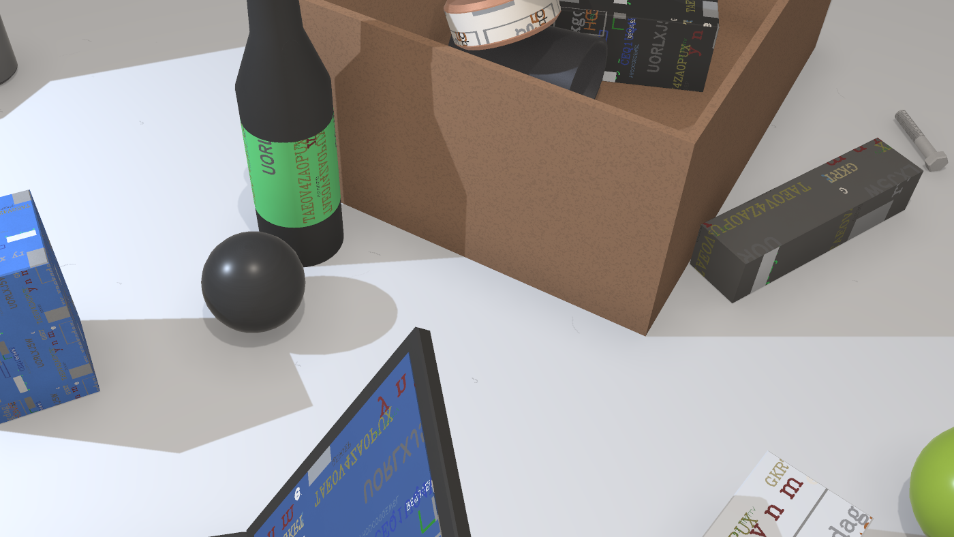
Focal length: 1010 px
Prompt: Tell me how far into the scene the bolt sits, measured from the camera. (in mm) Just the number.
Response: 821

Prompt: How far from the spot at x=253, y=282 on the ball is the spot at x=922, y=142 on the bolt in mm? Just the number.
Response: 550

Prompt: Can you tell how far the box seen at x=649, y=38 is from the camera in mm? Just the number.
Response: 837

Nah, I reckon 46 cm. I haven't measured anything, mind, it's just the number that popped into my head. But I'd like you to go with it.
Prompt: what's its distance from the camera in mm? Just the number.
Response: 837

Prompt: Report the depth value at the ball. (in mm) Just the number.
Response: 627

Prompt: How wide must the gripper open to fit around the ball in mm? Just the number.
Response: 65

